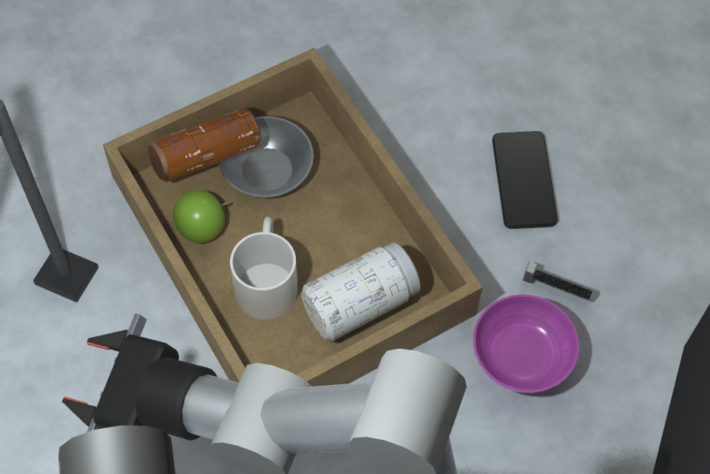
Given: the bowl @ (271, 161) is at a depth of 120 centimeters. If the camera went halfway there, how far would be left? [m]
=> 0.6 metres
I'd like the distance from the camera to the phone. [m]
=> 1.19 metres
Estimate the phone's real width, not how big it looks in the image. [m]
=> 0.05 metres
